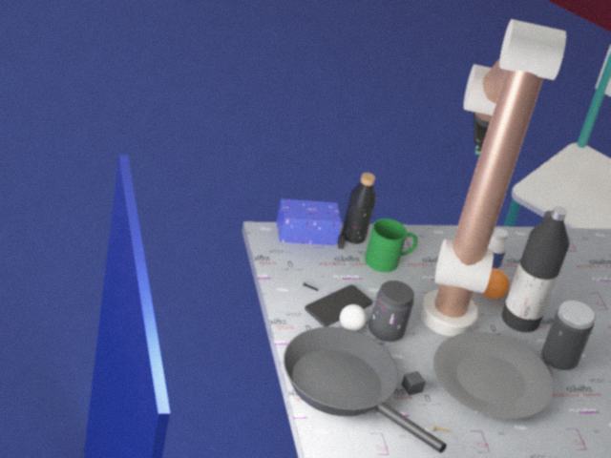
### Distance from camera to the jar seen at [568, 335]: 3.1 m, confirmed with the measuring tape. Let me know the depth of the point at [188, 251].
That's 4.6 m.

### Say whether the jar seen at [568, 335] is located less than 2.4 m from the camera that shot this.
No

